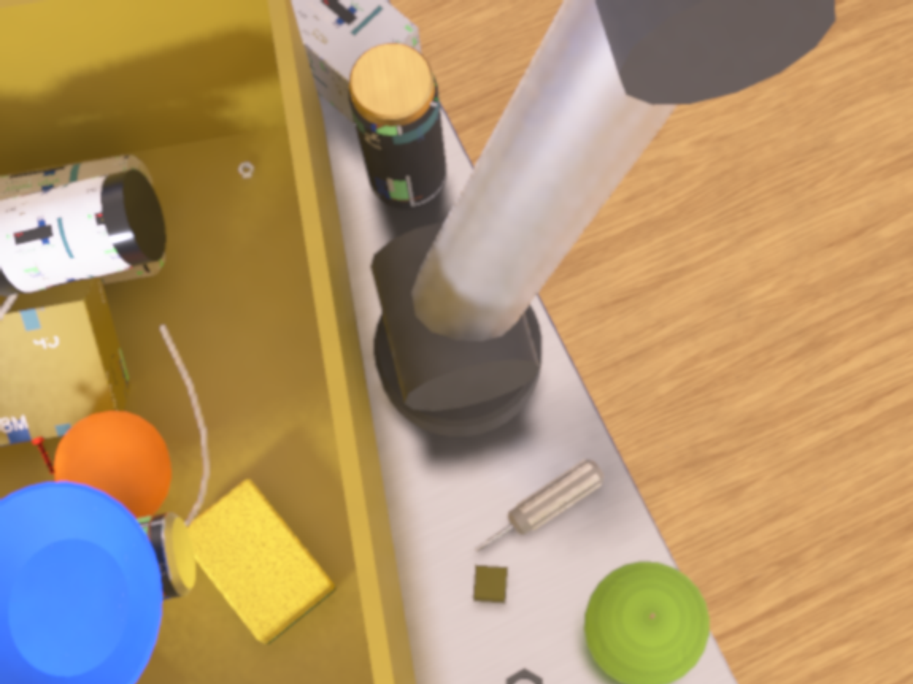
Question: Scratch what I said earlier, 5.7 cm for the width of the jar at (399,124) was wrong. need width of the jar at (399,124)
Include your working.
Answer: Depth ≈ 98.2 cm
Opposite edges: (358, 135), (440, 116)
Apparent span = sqrt((440 - 358)^2 + (135 - 116)^2) = 84 px
Focal length ≈ 1460 px
True span = depth * apparent span / focal length = 98.2 * 84 / 1460 = 5.6 cm
